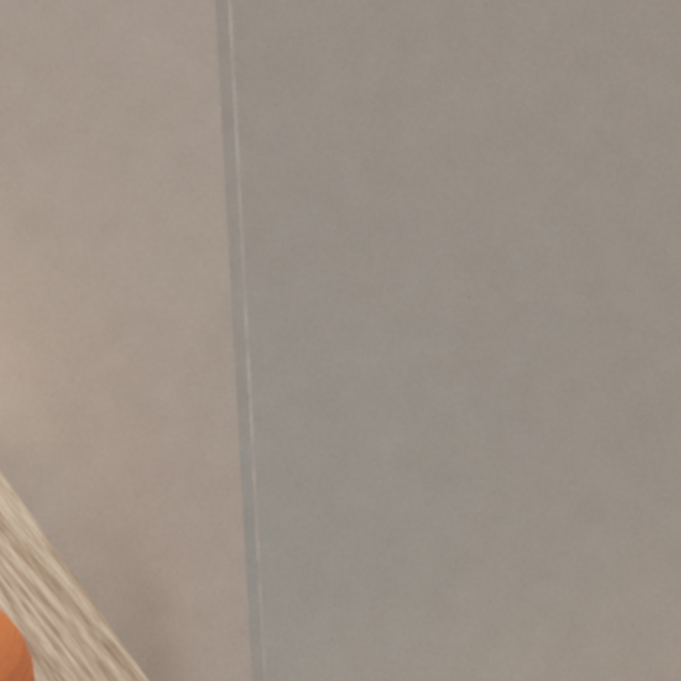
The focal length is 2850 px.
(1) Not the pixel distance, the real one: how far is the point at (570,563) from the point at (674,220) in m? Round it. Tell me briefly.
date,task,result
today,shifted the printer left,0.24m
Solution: That's roughly 0.11m.
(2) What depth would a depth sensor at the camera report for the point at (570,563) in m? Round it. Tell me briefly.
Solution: 0.87m or so.
